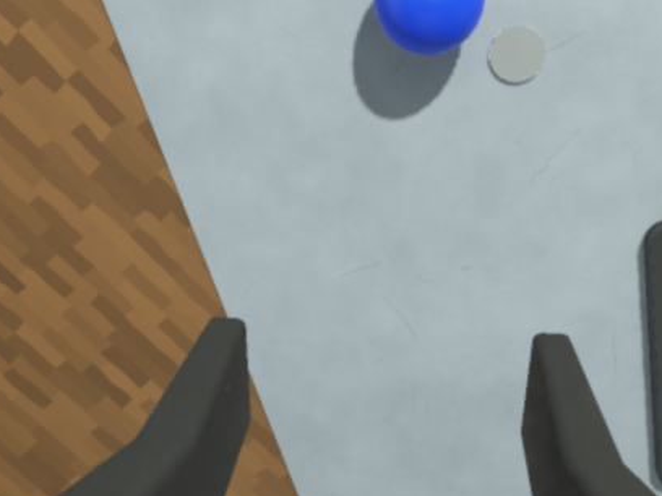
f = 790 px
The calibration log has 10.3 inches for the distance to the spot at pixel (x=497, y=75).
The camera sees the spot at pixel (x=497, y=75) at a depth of 10.3 inches.
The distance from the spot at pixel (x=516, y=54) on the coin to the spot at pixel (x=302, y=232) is 3.9 inches.
